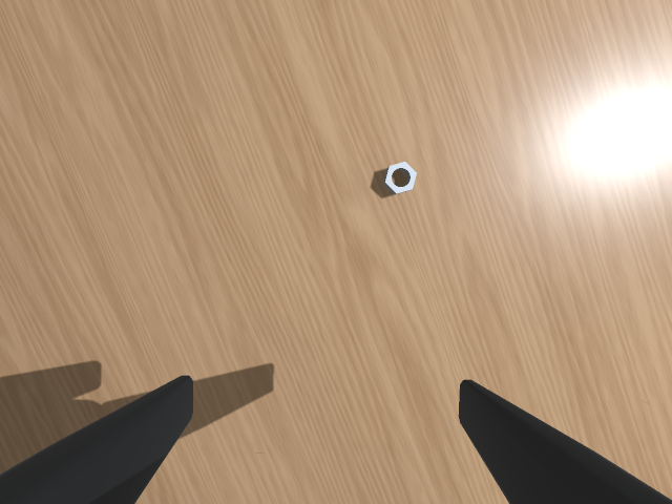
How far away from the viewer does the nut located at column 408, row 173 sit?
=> 0.207 metres
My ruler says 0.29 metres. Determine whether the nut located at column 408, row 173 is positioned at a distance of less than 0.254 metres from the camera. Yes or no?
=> no
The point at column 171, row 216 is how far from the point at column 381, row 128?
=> 0.186 metres
